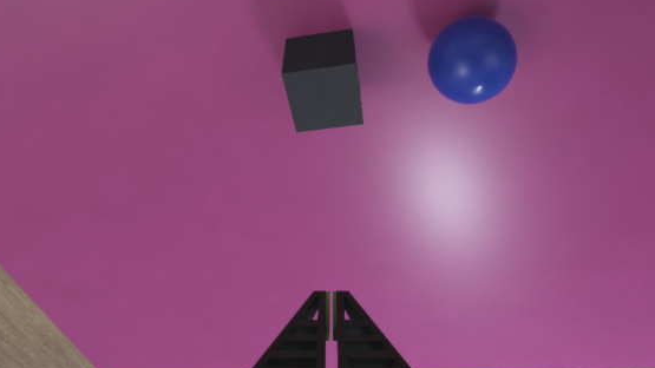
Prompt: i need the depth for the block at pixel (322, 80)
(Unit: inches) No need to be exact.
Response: 11 inches

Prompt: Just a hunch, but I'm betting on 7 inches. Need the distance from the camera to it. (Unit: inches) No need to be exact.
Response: 11 inches

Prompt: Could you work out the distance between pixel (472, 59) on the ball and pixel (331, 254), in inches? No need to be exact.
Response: 11 inches

